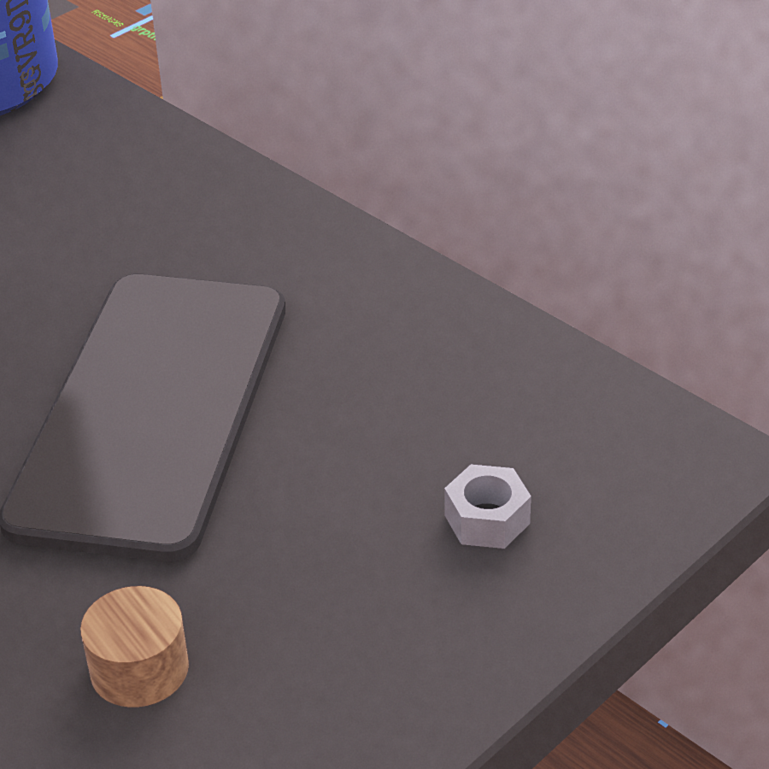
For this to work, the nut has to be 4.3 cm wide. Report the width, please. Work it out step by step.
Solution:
Distance ≈ 58.5 cm
Opposite edges: (446, 502), (530, 510)
Apparent span = √((530 - 446)² + (510 - 502)²) = 84 px
Focal length ≈ 1730 px
Real span = distance · apparent span / focal length = 58.5 · 84 / 1730 = 2.8 cm
